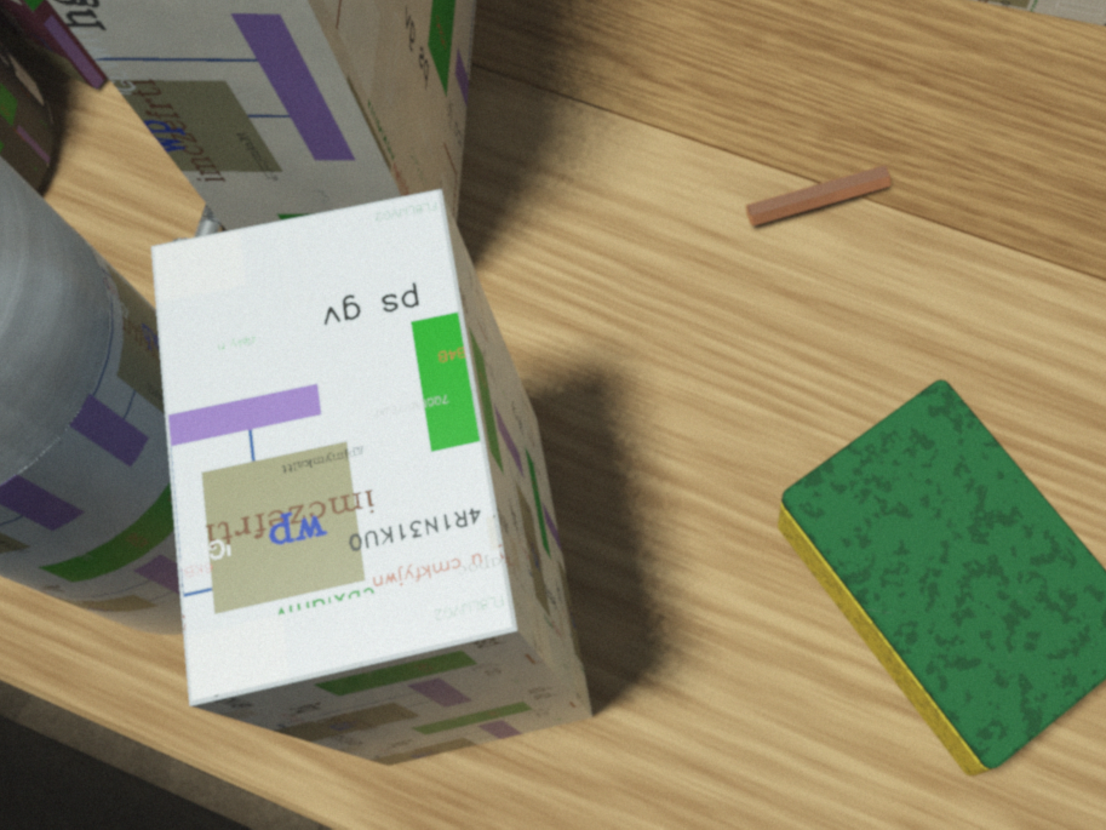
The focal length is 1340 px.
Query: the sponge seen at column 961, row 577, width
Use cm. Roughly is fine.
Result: Width-wise, the sponge seen at column 961, row 577 comes in at 7 cm.
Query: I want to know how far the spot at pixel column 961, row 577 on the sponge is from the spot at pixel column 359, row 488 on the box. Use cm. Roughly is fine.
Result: The spot at pixel column 961, row 577 on the sponge and the spot at pixel column 359, row 488 on the box are 19 cm apart.
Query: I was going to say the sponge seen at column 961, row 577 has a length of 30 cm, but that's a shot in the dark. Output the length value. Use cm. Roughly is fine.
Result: The longest visible dimension of the sponge seen at column 961, row 577 is 10 cm.
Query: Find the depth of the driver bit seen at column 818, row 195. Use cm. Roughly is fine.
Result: The distance from the camera to the driver bit seen at column 818, row 195 is 46 cm.
